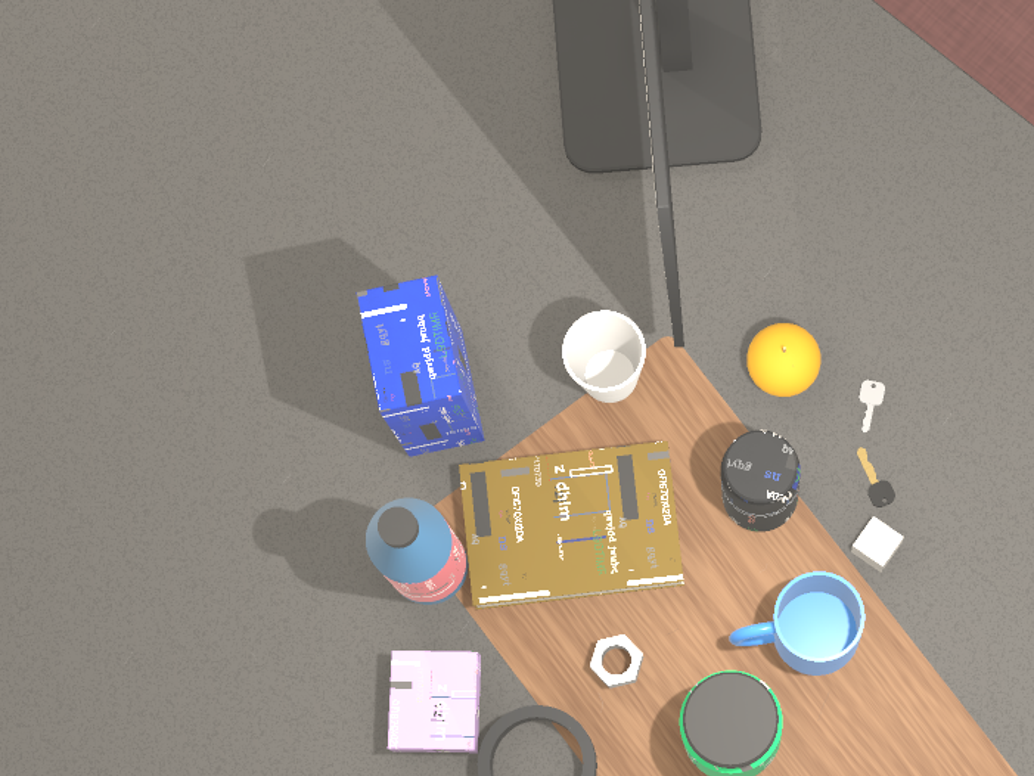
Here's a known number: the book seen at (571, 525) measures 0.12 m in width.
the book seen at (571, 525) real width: 0.12 m
